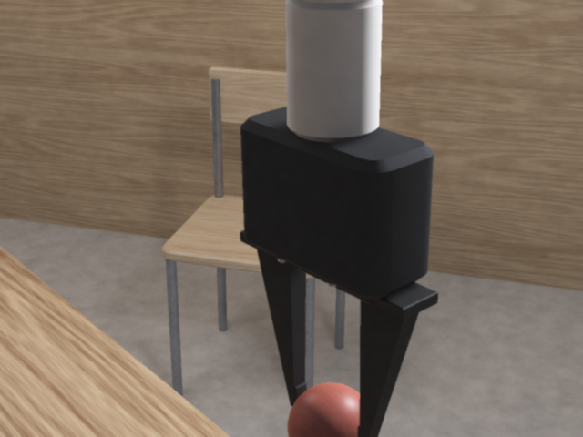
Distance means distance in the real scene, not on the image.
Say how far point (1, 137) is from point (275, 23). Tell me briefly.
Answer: About 1.228 meters.
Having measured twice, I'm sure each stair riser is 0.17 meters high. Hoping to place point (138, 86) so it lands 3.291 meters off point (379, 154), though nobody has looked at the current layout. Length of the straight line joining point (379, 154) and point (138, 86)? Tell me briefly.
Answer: 3.106 meters or so.
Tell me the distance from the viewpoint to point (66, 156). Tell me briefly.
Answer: Looks like 3.6 meters.
